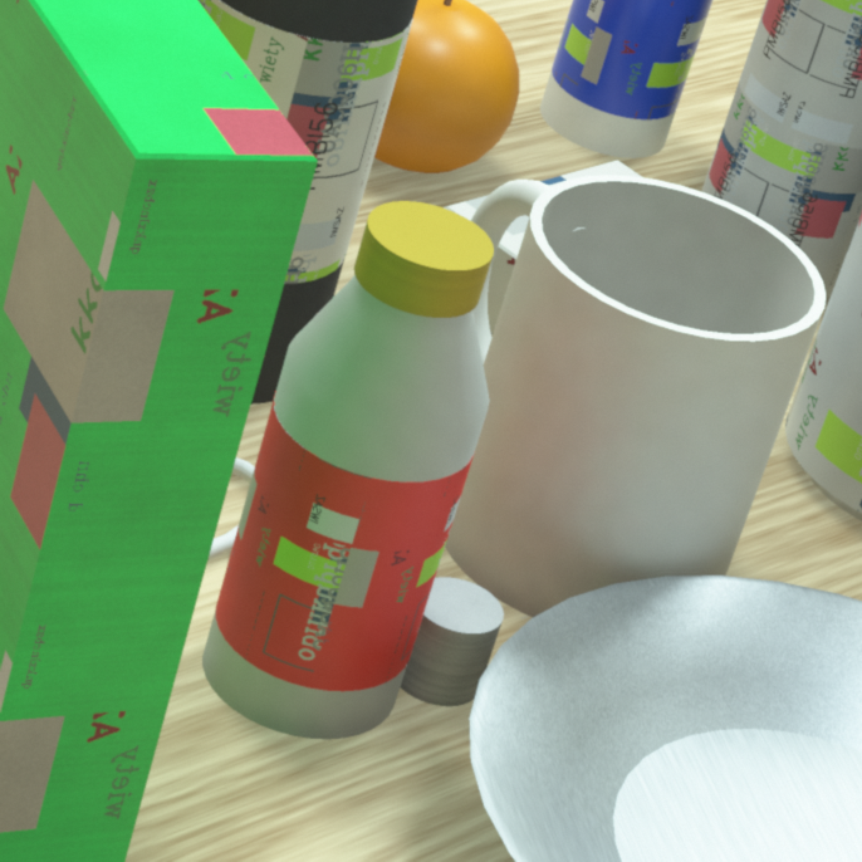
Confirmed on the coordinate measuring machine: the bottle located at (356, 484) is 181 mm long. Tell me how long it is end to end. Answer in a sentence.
The true length of the bottle located at (356, 484), not its pixel size, is 181 mm.
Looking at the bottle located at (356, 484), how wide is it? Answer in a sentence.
The bottle located at (356, 484) has a width of 65 mm.
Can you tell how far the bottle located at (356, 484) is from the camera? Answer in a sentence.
The distance from the camera to the bottle located at (356, 484) is 1054 mm.
